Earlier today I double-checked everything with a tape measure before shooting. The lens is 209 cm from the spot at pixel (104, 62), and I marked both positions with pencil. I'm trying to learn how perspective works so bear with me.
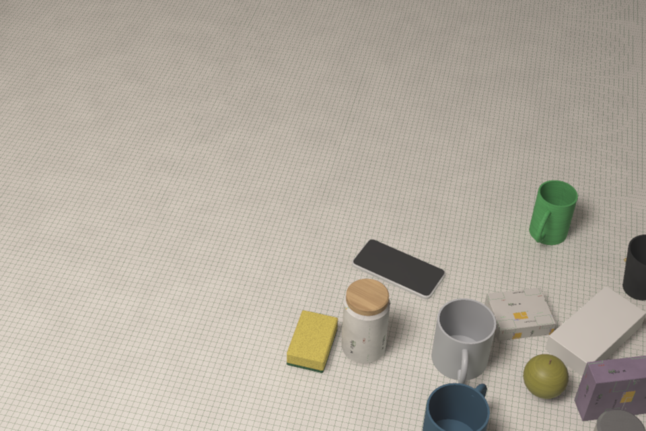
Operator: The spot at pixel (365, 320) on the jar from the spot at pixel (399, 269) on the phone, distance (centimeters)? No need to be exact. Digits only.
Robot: 23
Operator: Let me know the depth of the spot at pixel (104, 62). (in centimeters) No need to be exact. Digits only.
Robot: 209
